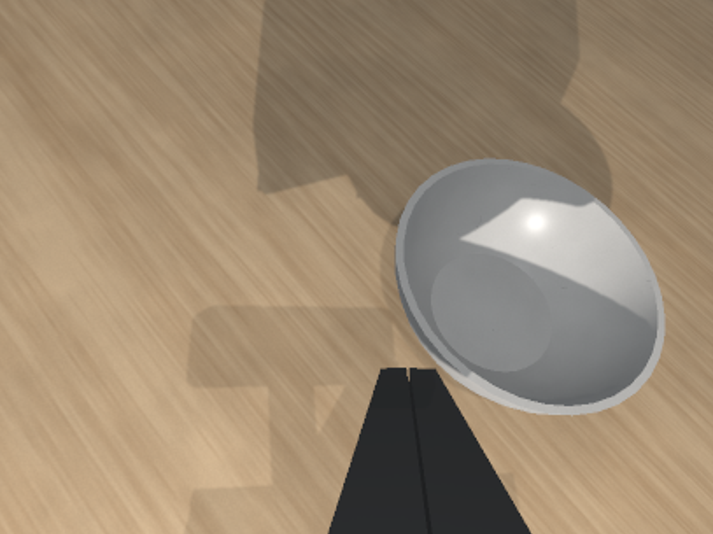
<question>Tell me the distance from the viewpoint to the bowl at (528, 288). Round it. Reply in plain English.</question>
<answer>Estimated at 22cm.</answer>
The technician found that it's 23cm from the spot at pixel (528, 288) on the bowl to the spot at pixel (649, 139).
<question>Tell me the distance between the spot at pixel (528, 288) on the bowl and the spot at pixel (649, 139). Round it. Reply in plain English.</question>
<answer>The answer is 23cm.</answer>
